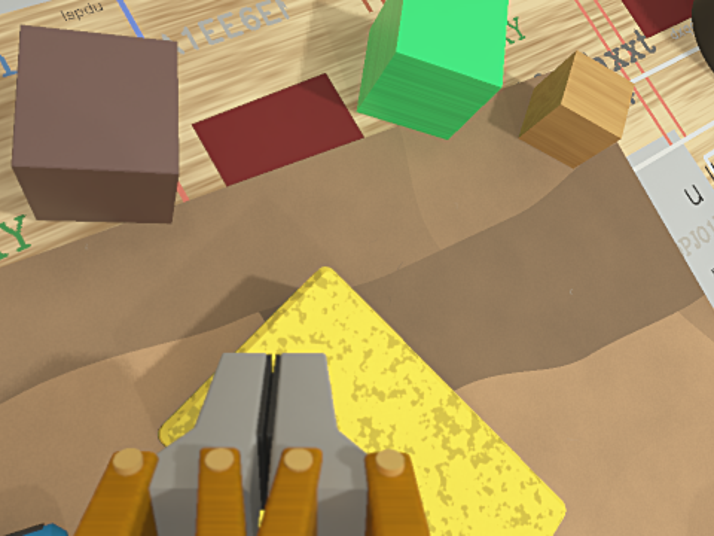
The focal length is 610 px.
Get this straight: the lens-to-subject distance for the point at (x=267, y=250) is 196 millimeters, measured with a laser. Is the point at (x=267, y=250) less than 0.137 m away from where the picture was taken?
No
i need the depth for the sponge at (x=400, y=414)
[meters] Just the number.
0.166
